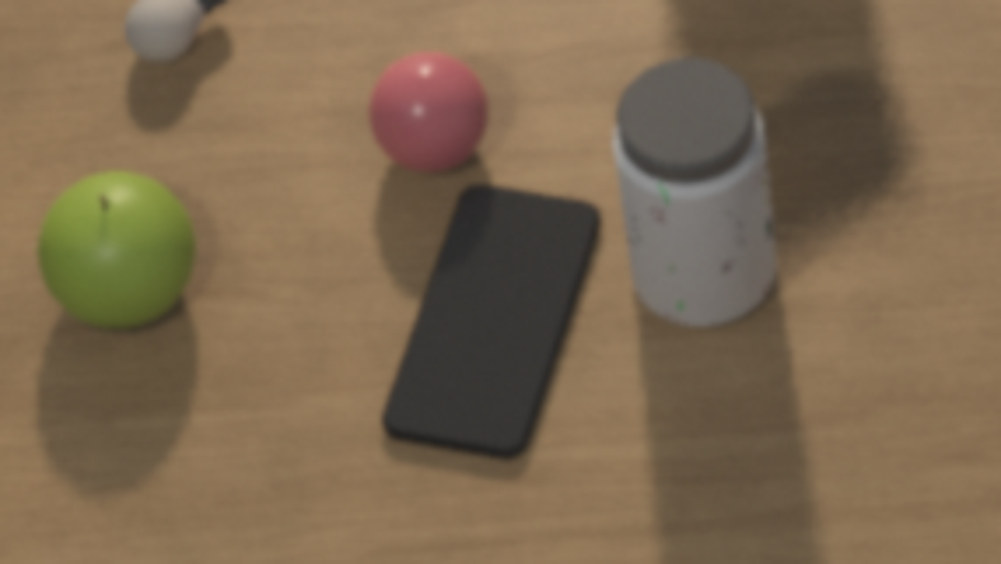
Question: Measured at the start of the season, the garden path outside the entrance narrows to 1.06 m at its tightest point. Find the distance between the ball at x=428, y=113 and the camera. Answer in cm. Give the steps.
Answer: Real size ≈ 5.5 cm
Endpoints: (369, 112), (488, 112)
Apparent size = 488 - 369 = 119 px
Focal length ≈ 5100 px
Depth = focal length · real size / apparent size = 5100 · 5.5 / 119 = 235.7 cm
